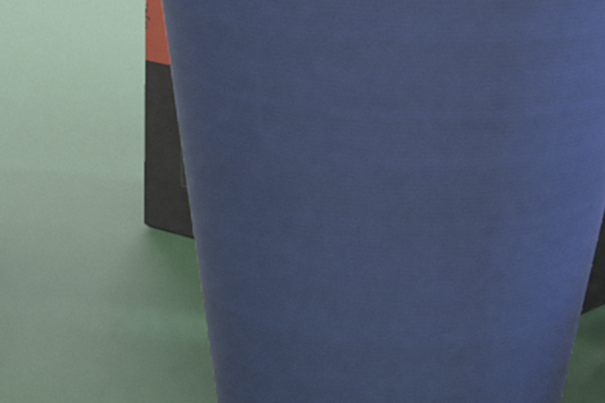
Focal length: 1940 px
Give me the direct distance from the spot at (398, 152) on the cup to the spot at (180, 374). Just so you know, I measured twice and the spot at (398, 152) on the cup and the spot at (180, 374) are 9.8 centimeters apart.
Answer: 9.8 centimeters.
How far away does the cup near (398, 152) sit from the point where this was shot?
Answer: 34.2 centimeters.
